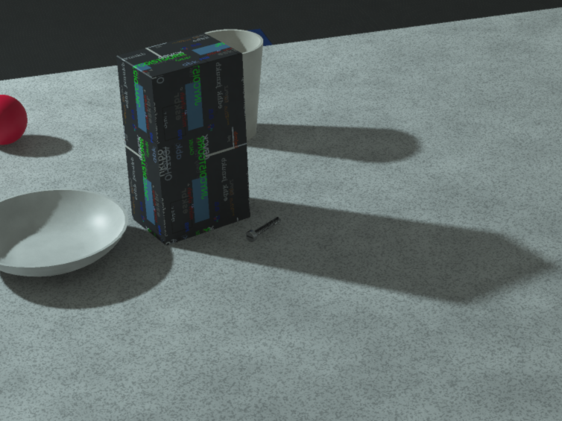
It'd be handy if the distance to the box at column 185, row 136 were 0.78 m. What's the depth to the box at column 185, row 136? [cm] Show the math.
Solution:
True span ≈ 11.8 cm
Edges: (125, 145), (246, 133)
Apparent span = √((246 − 125)² + (145 − 133)²) = 122 px
Focal length ≈ 1340 px
Distance from the camera = focal length × true span ÷ apparent span = 1340 × 11.8 ÷ 122 = 129.6 cm
